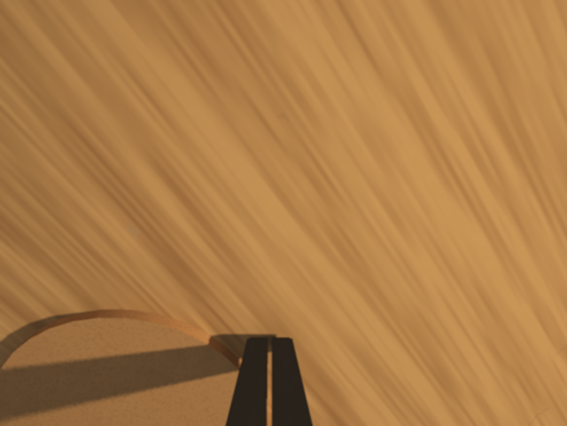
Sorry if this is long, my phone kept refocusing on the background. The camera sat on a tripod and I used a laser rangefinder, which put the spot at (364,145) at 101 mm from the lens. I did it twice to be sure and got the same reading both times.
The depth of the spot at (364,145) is 101 mm.
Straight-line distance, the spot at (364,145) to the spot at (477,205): 39 mm.
